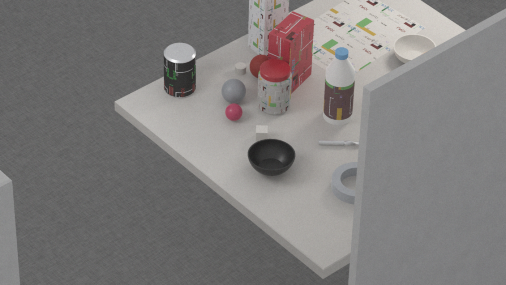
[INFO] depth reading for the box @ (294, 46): 4.5 meters.
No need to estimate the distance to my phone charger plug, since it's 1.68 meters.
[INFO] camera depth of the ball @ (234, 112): 4.48 meters.
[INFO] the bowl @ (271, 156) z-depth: 4.41 meters.
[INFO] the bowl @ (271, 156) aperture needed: 0.1 meters.
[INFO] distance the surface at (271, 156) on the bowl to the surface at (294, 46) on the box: 0.27 meters.
